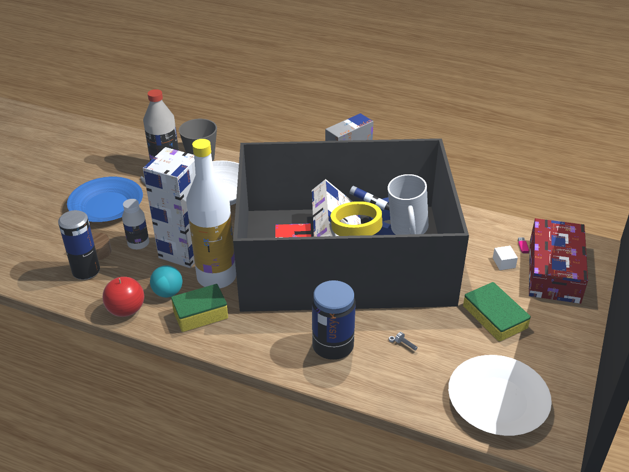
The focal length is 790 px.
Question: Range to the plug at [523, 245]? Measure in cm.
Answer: approx. 157 centimeters

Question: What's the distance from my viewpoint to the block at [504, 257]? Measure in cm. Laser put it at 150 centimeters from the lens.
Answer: 150 centimeters

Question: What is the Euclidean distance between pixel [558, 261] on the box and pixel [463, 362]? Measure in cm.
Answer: approx. 29 centimeters

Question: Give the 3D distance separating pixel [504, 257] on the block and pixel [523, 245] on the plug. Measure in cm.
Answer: approx. 8 centimeters

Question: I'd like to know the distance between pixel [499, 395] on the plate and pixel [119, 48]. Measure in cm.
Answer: approx. 287 centimeters

